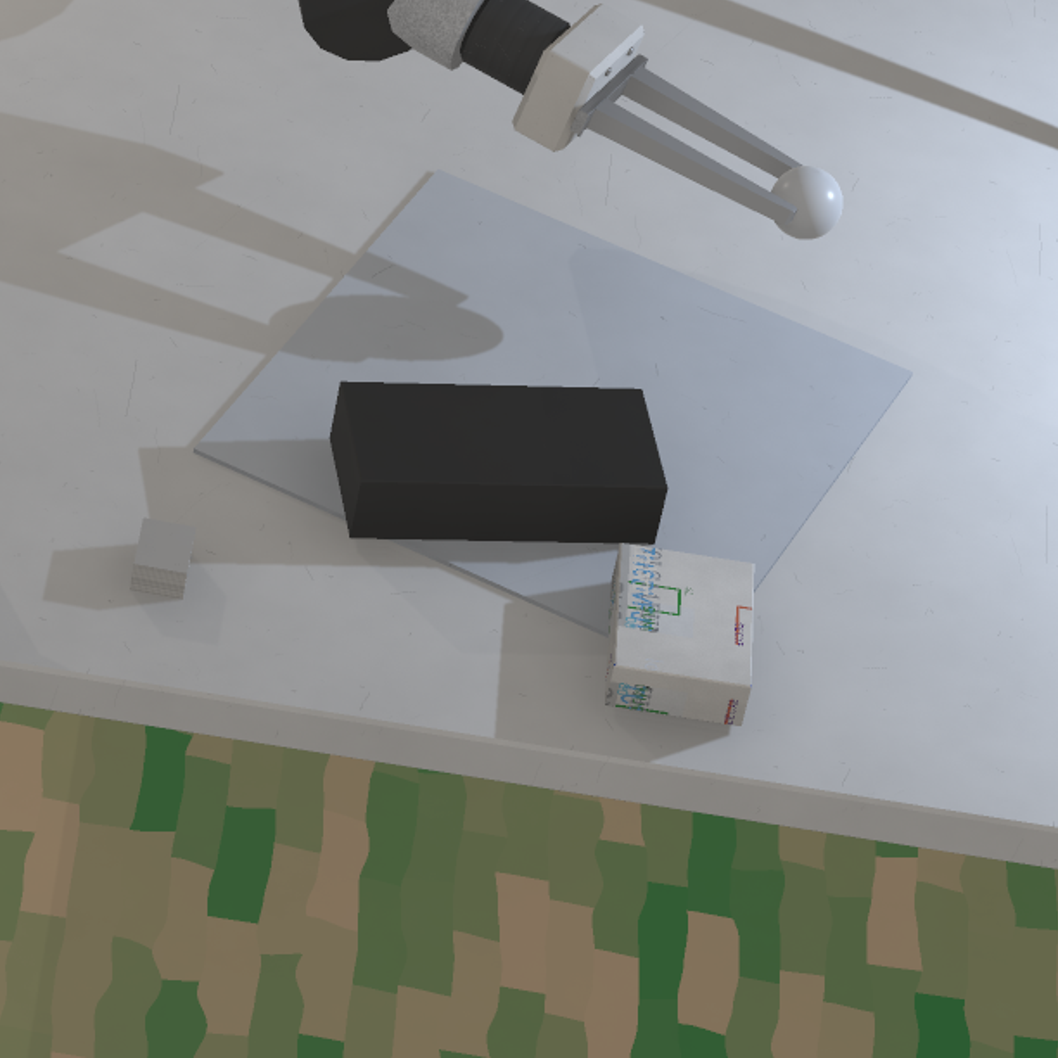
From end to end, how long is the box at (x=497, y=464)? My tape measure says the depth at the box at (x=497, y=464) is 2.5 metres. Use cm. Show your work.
Distance from the camera = 250.0 cm (from the question)
Edge pixels: (333, 459), (660, 466)
Size in the image = √((660 - 333)² + (466 - 459)²) = 327 px
Focal length ≈ 6210 px
Actual size = distance from the camera · size in the image / focal length = 250.0 · 327 / 6210 = 13.2 cm
